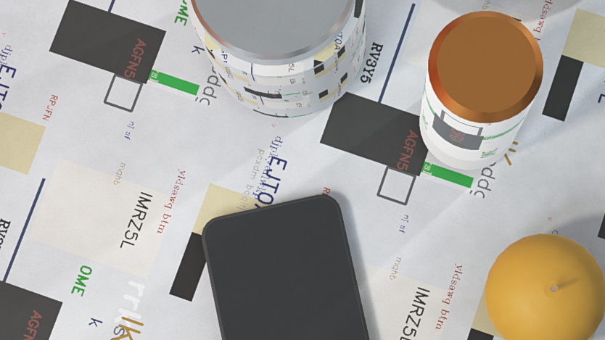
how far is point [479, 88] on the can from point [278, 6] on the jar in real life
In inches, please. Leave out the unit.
4
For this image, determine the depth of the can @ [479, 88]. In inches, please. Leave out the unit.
24.4
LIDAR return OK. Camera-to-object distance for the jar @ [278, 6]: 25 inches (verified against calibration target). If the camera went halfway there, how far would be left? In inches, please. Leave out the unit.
12.5
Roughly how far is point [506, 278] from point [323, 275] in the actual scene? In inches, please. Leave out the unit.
4
